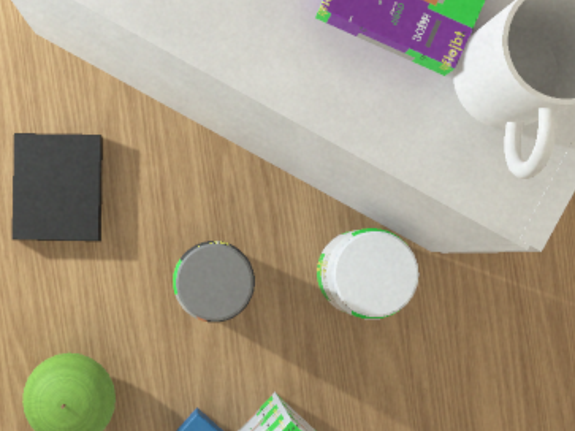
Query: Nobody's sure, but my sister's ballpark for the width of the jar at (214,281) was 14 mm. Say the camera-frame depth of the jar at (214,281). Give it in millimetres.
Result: ~802 mm.
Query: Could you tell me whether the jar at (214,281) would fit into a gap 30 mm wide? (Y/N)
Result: N.
